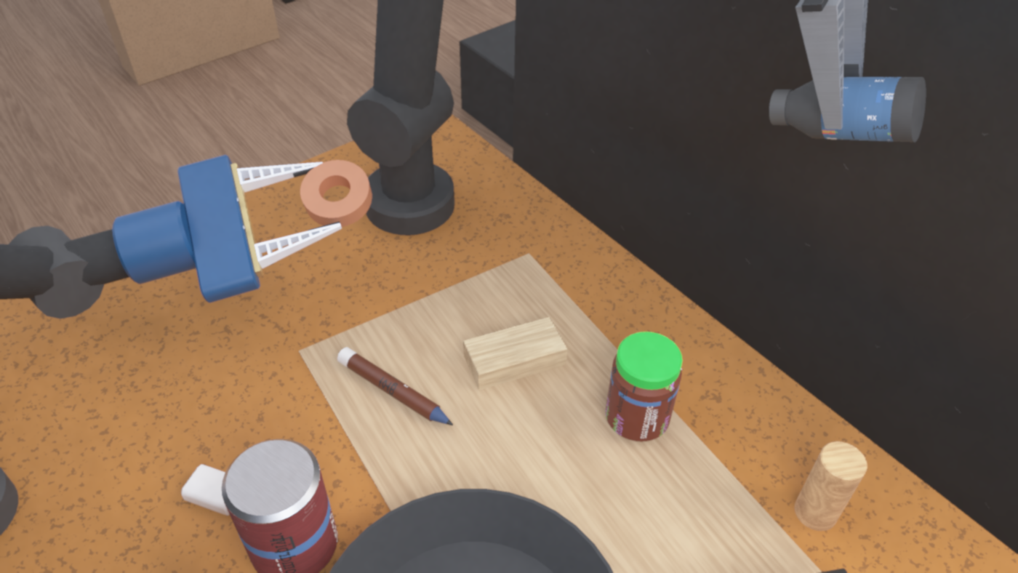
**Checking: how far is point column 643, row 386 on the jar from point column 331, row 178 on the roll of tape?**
Around 382 millimetres.

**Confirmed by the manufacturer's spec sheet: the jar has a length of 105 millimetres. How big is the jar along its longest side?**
105 millimetres.

